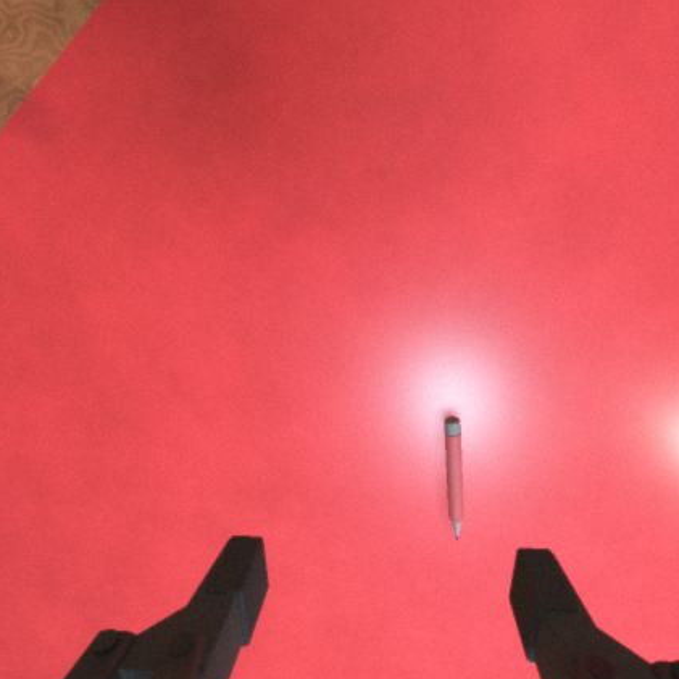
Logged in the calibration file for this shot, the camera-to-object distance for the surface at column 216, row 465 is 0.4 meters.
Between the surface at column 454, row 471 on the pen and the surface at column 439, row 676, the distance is 0.29 meters.
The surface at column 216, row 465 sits 0.4 meters from the camera.
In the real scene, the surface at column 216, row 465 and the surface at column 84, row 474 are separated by 0.14 meters, point to point.
